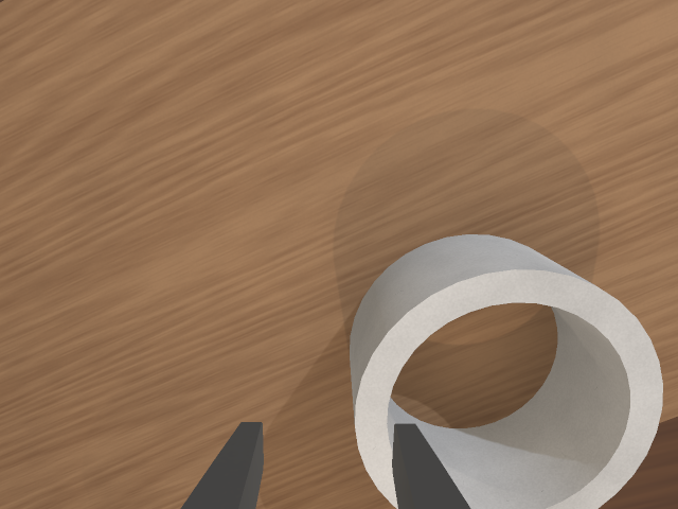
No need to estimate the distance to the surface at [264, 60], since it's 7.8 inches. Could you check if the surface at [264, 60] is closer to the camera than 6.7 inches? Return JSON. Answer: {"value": false}
